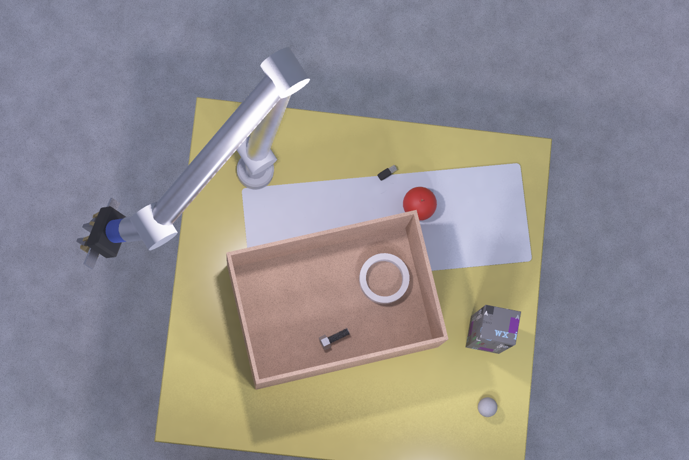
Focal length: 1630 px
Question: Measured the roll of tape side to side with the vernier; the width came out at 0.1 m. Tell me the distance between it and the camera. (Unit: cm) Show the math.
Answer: Physical size = 10.0 cm (given)
Opposite edges: (366, 296), (402, 260)
Size in pixels = √((402 − 366)² + (296 − 260)²) = 51 px
Distance = focal length × physical size / size in pixels = 1630 × 10.0 / 51 = 319.6 cm
